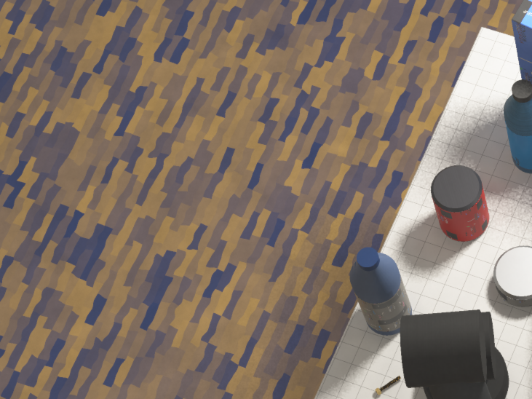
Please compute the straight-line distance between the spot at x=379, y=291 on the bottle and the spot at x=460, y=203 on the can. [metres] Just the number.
0.19
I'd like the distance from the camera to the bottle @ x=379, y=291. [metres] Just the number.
2.82
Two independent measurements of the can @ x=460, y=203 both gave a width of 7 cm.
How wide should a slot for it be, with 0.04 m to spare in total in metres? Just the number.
0.11
